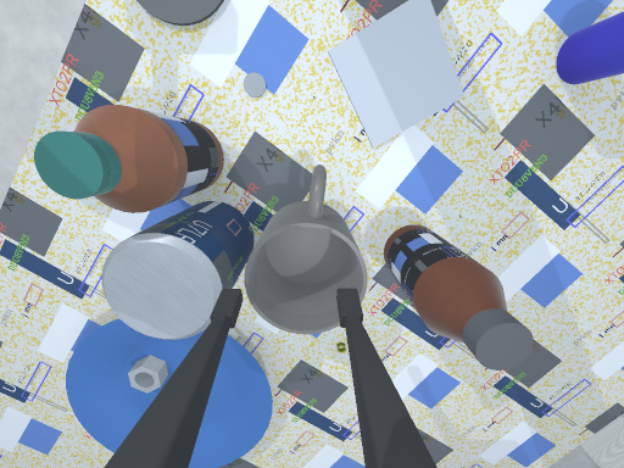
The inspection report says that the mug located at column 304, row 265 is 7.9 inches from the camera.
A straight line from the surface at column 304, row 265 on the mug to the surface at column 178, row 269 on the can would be 3.8 inches long.
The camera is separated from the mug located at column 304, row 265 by 7.9 inches.
